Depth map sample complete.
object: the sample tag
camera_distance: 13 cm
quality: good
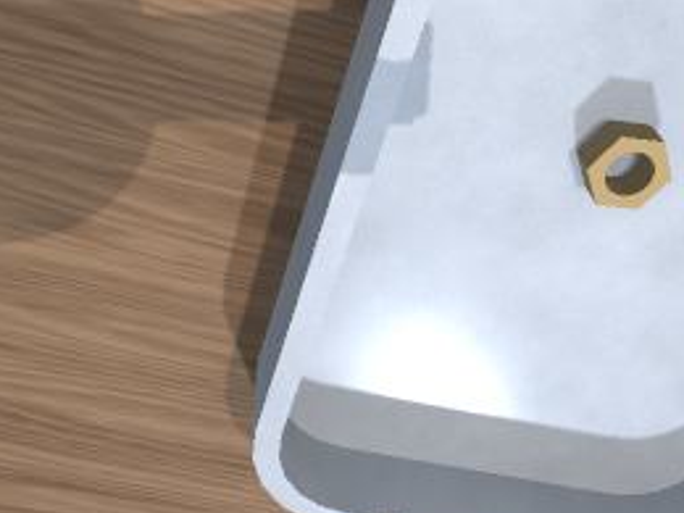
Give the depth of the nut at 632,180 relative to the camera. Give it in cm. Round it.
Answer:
Somewhere near 23 cm.
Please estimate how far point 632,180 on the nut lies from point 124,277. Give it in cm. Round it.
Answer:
Roughly 14 cm.
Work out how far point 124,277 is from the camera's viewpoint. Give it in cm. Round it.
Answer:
I'd say 24 cm.
